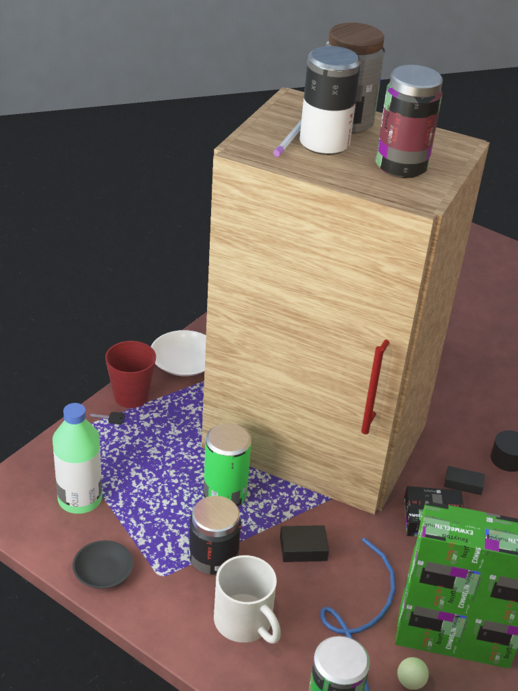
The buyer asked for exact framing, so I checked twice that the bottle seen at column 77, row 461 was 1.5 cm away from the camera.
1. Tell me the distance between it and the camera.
I think there's been a mix-up: it looks like 1.46 metres, not 1.5 cm.
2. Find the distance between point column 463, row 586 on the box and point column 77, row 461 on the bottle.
0.55 metres
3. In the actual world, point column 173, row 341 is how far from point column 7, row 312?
1.3 metres
